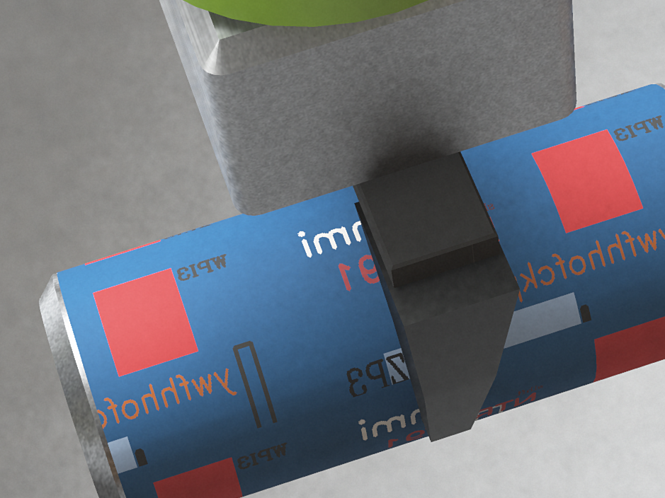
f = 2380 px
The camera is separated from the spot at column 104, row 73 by 186.7cm.
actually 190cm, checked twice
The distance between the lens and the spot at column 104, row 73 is 190cm.
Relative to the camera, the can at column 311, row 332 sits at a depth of 45.1cm.
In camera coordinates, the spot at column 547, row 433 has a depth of 170.4cm.
